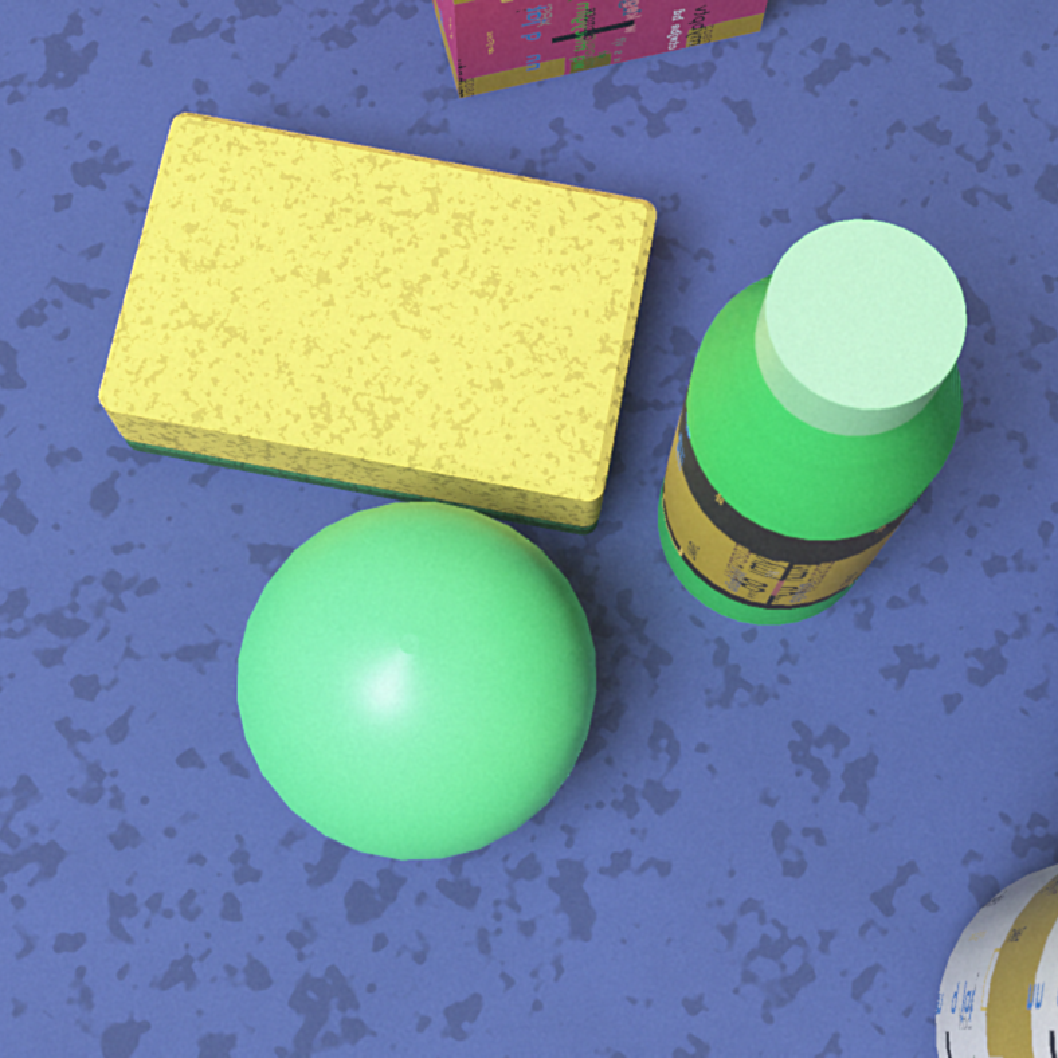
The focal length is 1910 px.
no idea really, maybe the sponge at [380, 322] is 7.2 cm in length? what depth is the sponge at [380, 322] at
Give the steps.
Actual size ≈ 9.8 cm
Endpoints: (131, 275), (626, 370)
Apparent size = √((626 - 131)² + (370 - 275)²) = 504 px
Depth = focal length · actual size / apparent size = 1910 · 9.8 / 504 = 37.1 cm
